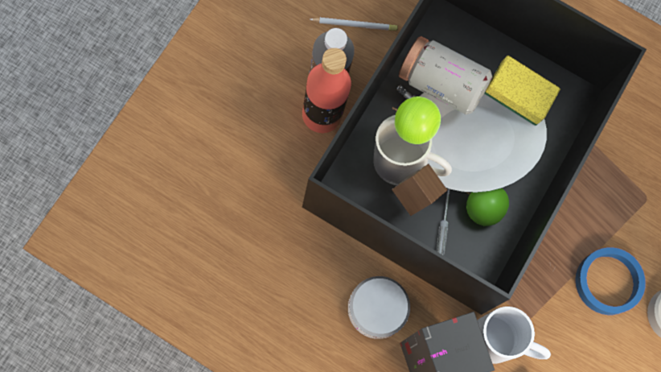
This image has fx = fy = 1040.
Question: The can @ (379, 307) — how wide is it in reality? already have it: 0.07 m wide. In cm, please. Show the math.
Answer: Physical span = 7.0 cm, as given
So the width is 7.0 cm.
